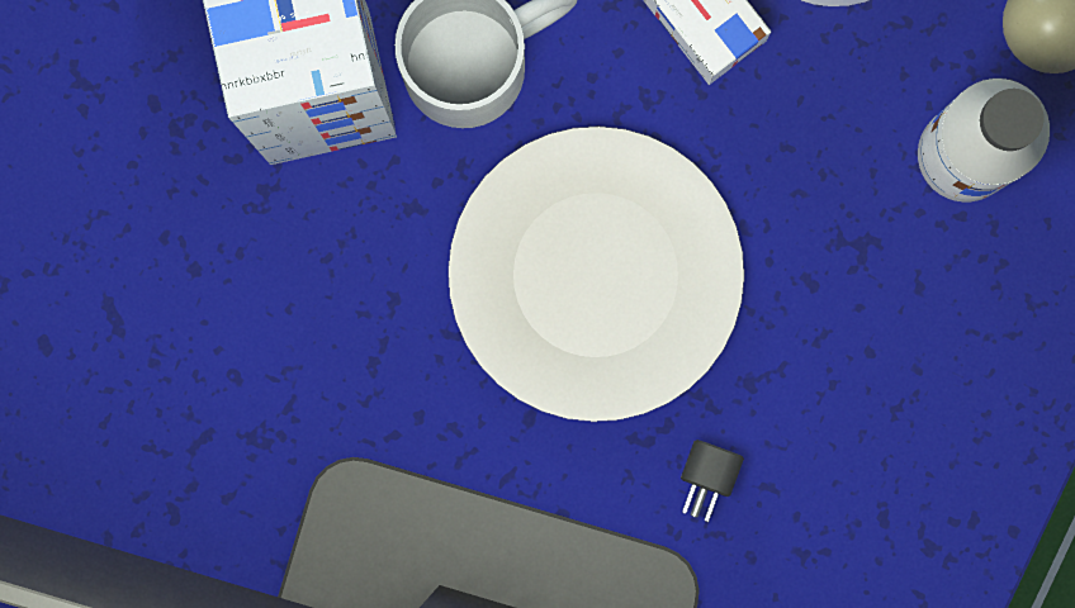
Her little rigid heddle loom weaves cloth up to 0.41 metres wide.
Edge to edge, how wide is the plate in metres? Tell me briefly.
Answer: Edge to edge, the plate spans 0.16 metres.
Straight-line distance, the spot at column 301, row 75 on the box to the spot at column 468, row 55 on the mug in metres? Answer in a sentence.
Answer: From the spot at column 301, row 75 on the box to the spot at column 468, row 55 on the mug it is 0.23 metres.
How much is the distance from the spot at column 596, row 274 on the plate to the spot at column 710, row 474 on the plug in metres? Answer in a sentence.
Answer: The vector from the spot at column 596, row 274 on the plate to the spot at column 710, row 474 on the plug has a length of 0.13 metres.
